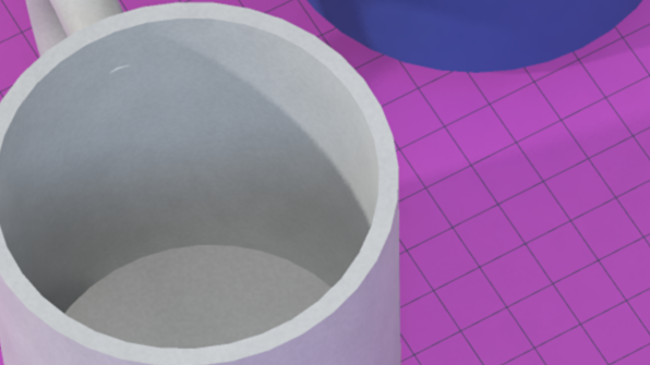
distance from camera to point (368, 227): 70 centimeters
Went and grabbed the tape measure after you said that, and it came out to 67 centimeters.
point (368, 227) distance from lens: 67 centimeters
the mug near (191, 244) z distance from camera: 71 centimeters
